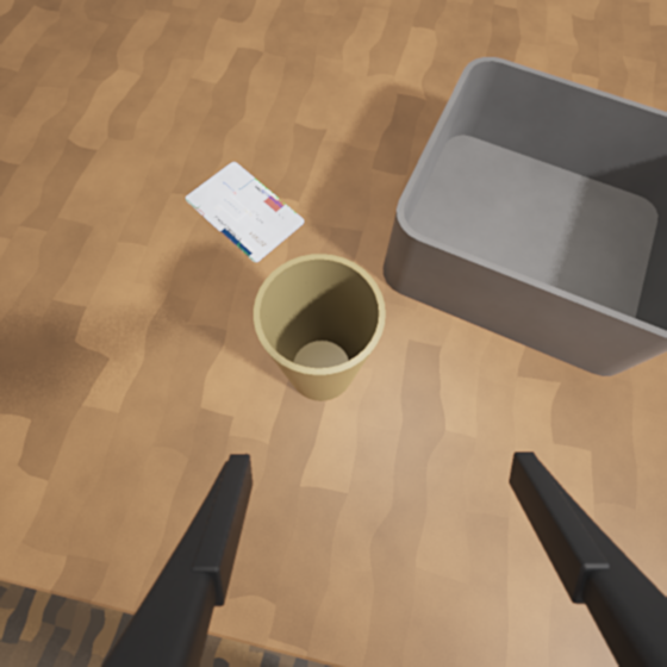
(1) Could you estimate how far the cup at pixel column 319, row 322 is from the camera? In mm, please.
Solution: 292 millimetres or so.
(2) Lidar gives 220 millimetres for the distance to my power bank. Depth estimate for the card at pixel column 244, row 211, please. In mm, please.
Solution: I'd estimate 360 millimetres.
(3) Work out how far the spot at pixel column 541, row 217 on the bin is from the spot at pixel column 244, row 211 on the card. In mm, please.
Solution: I'd say 240 millimetres.
